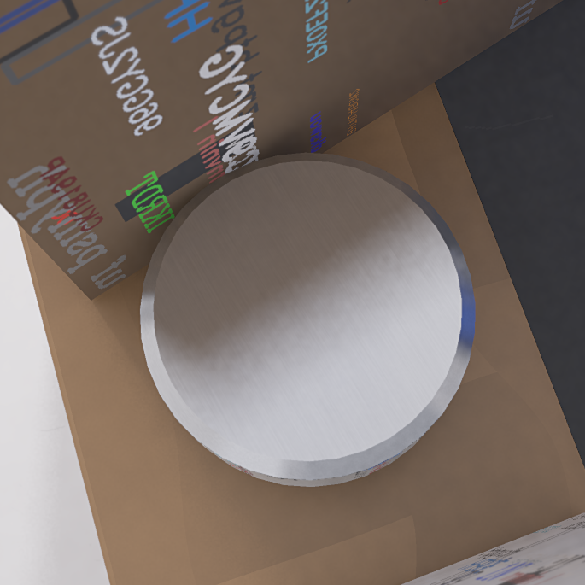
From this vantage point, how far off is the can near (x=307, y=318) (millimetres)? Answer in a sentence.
Along the camera's viewing axis, the can near (x=307, y=318) is 232 millimeters out.
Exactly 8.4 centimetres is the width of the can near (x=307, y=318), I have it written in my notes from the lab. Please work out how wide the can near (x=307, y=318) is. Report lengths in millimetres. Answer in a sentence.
The true width of the can near (x=307, y=318) is 84 millimeters.
